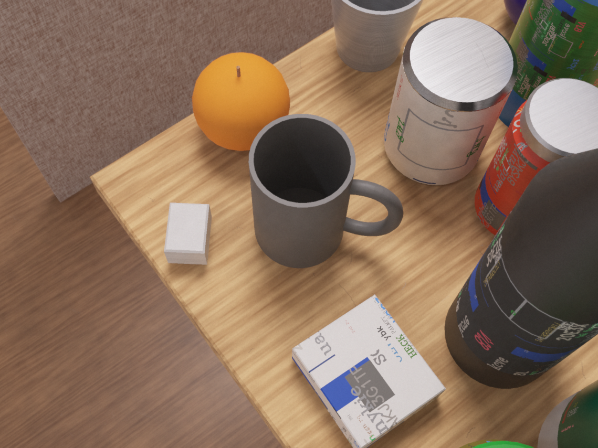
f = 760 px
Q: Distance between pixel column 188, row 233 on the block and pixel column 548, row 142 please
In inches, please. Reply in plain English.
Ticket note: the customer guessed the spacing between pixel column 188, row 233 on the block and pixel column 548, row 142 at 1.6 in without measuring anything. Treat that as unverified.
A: About 9.6 in apart.
